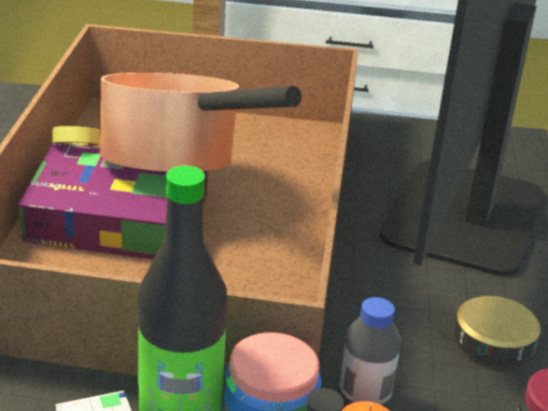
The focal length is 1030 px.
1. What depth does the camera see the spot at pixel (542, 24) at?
about 403.4cm
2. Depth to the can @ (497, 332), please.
about 110.2cm
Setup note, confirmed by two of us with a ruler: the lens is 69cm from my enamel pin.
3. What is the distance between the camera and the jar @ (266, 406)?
about 88.5cm
